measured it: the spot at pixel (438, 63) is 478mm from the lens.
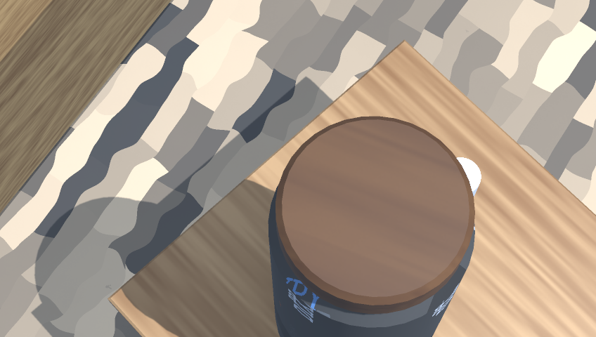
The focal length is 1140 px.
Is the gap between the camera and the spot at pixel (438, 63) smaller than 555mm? yes
